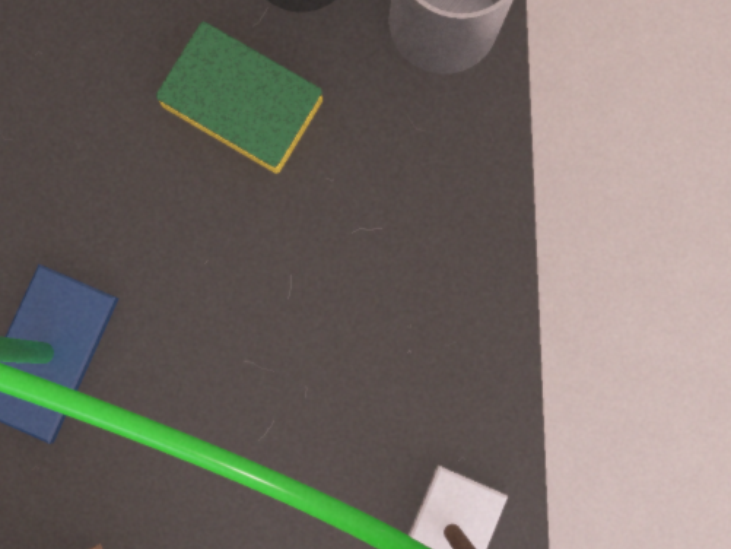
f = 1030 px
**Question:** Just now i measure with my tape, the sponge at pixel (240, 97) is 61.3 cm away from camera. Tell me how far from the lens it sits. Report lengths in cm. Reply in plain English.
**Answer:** That's given as 61.3 cm.

